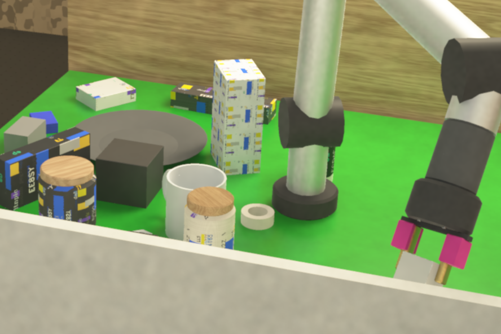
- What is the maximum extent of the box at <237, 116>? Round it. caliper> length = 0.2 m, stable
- 0.2 m
